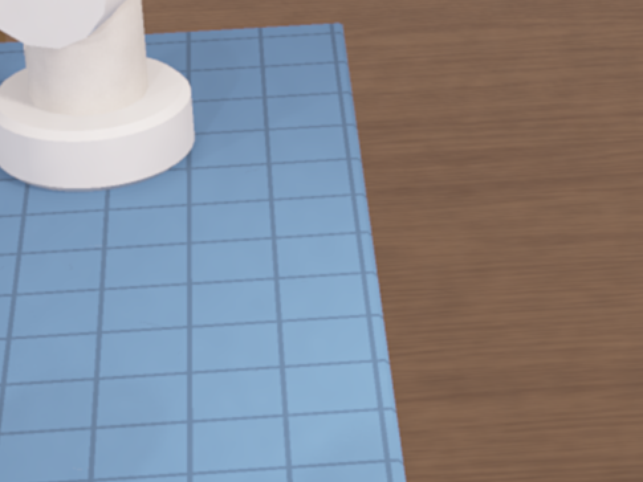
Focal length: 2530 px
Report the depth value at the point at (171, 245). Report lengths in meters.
around 1.27 m
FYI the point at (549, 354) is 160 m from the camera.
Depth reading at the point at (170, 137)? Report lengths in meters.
around 1.34 m
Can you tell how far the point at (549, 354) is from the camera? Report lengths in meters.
160 m can't be right. It looks like about 3 m.
